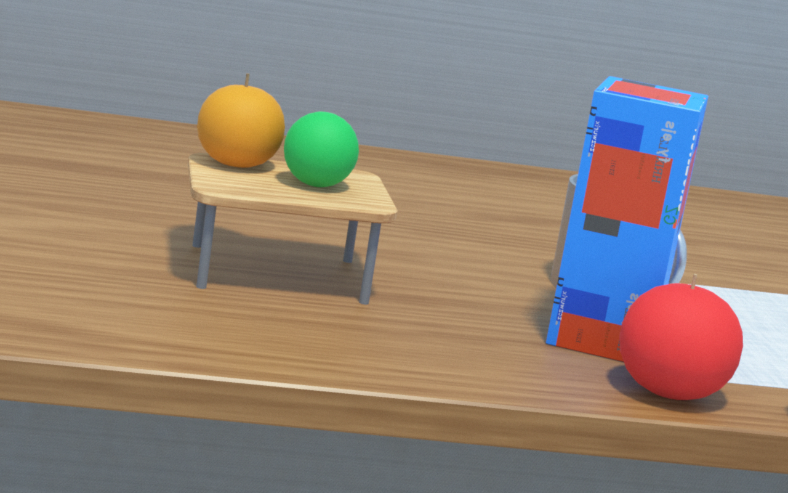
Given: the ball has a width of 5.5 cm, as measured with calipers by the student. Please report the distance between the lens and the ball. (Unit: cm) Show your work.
Physical size = 5.5 cm, as given
Endpoints: (284, 149), (358, 149)
Size in pixels = 358 - 284 = 74 px
Focal length: about 1570 px
Depth = focal length * physical size / size in pixels = 1570 * 5.5 / 74 = 116.7 cm
